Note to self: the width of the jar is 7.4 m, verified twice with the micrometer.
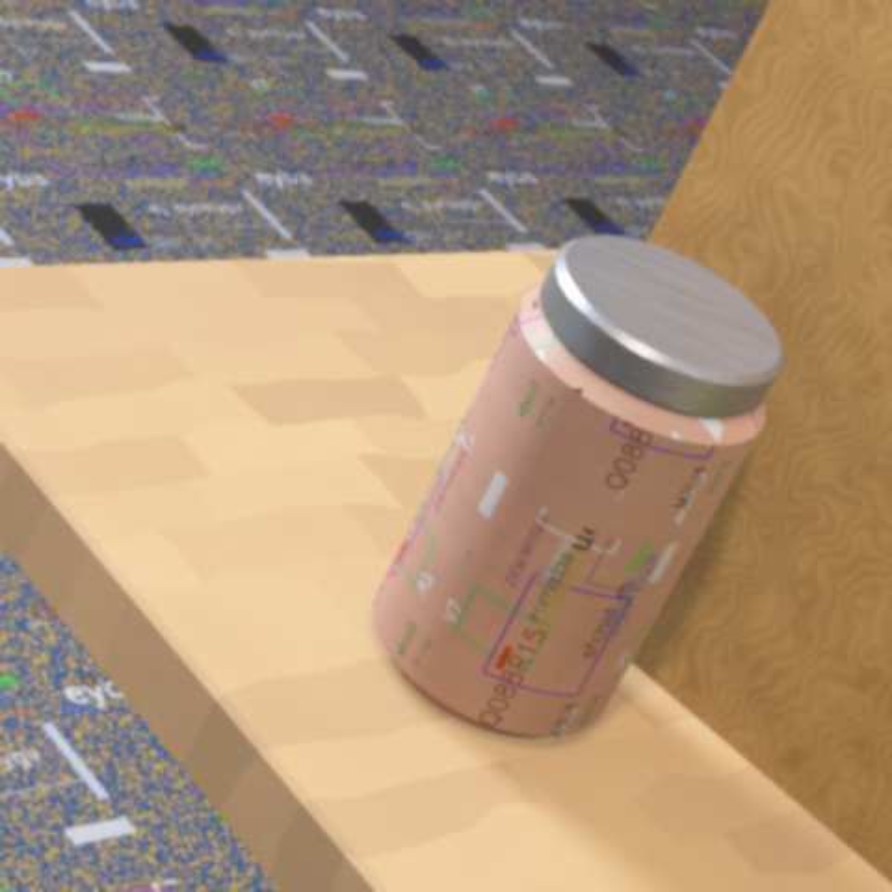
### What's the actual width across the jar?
Roughly 7.4 centimeters. The 7.4 m figure must have the wrong number or unit.

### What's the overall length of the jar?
Approximately 14.6 centimeters

